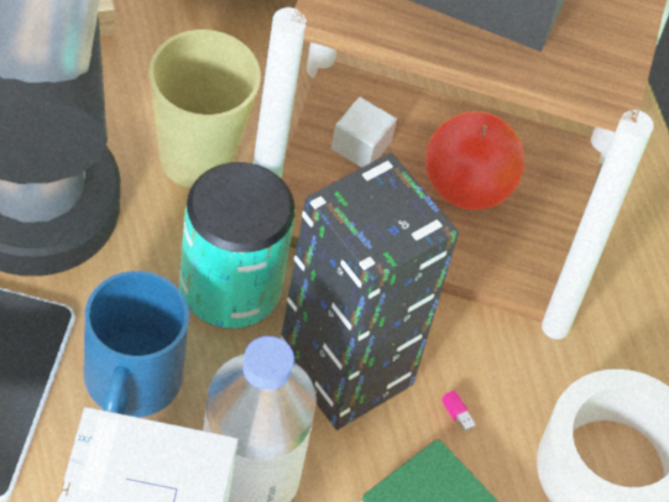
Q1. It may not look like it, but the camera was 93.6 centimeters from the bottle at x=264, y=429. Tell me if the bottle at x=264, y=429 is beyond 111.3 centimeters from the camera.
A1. no

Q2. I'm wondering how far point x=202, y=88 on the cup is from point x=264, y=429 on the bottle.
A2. It comes to 25.2 centimeters.

